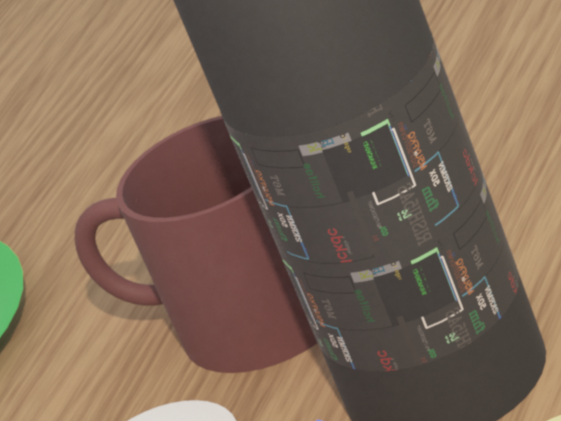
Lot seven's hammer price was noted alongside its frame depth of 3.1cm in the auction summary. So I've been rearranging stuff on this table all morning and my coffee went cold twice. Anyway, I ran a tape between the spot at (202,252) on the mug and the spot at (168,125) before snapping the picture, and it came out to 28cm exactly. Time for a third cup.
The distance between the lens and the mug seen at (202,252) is 108.3cm.
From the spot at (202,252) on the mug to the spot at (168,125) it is 28cm.
